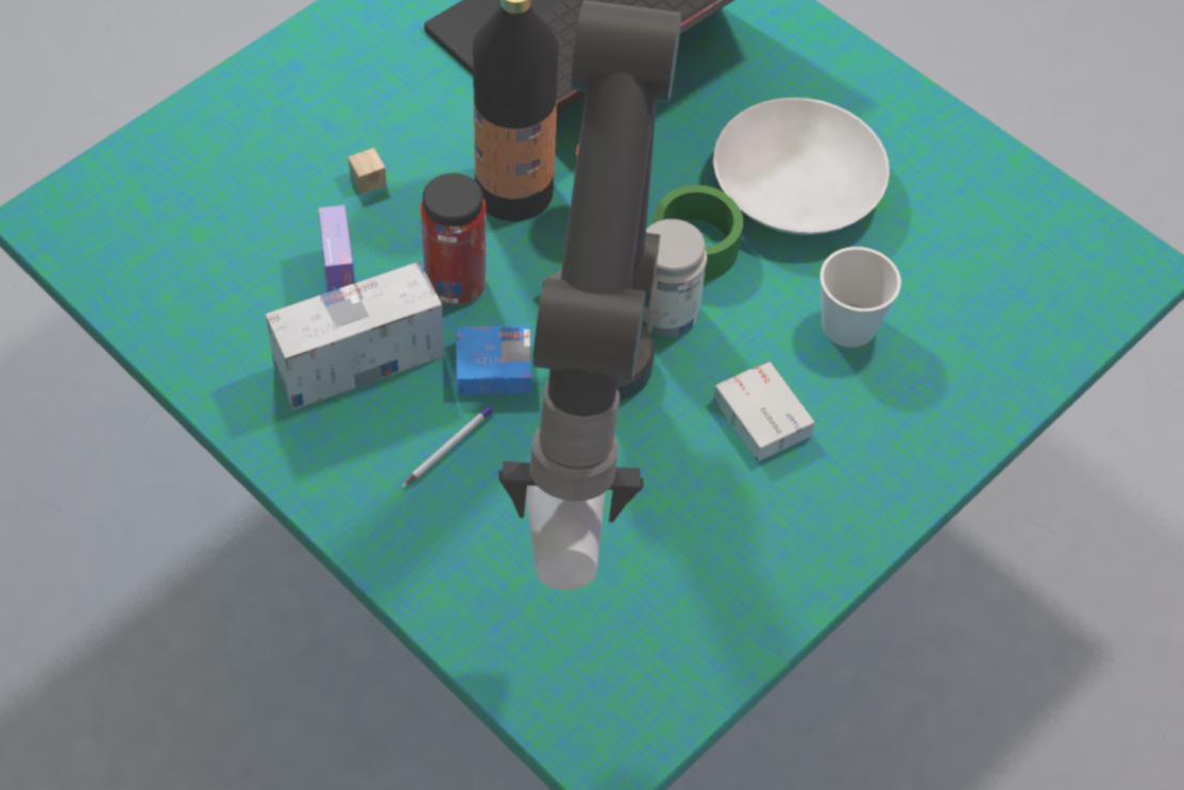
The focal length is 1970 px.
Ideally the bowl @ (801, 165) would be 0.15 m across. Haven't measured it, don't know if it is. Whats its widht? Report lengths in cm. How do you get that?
Distance from the camera: about 218.4 cm
Edge pixels: (714, 166), (888, 166)
Apparent size = 888 - 714 = 174 px
Real size = distance from the camera * apparent size / focal length = 218.4 * 174 / 1970 = 19.3 cm
